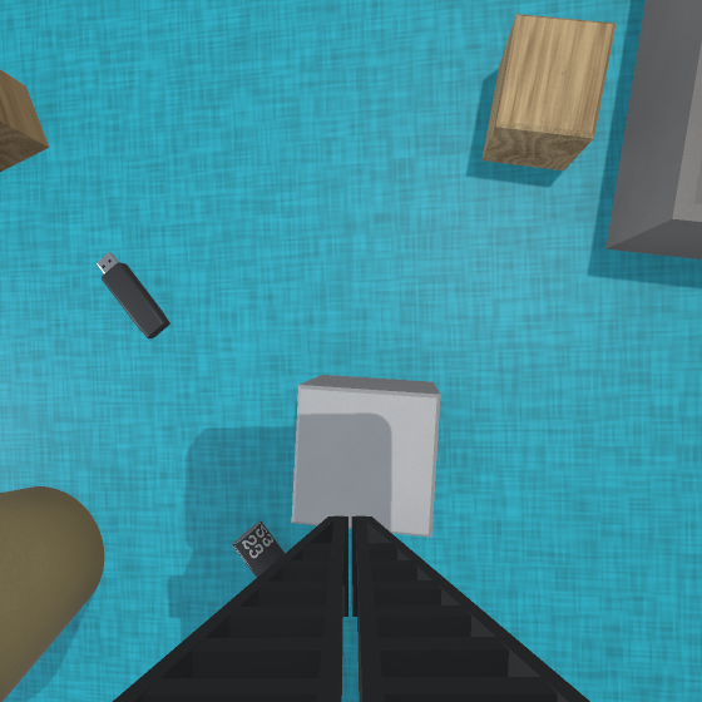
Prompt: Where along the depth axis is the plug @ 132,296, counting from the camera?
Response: Approximately 19.9 cm

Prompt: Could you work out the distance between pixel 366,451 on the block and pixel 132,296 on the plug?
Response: Approximately 12.1 cm

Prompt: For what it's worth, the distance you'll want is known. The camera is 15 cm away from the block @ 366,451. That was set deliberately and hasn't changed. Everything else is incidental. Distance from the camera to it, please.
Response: 15 cm

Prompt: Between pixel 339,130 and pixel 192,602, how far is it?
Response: Approximately 20.8 cm

